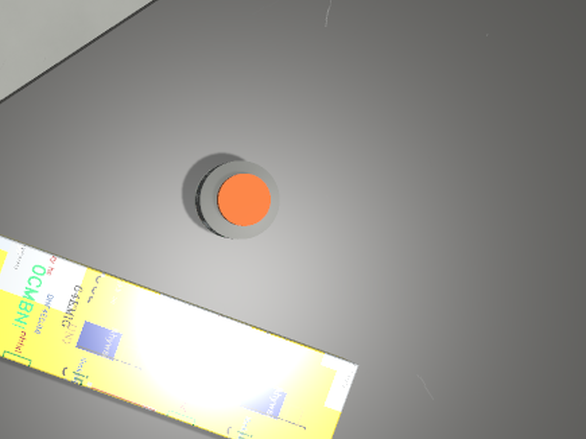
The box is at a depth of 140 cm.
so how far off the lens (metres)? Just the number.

1.4

